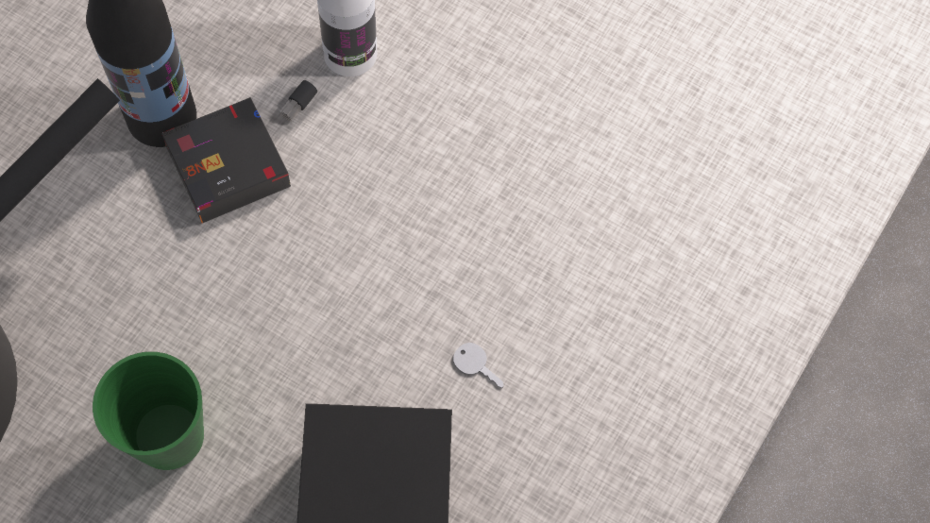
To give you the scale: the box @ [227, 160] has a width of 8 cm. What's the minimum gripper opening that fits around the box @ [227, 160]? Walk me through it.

True size = 8.0 cm (your figure)
There's nothing to calculate: the width is 8.0 cm.
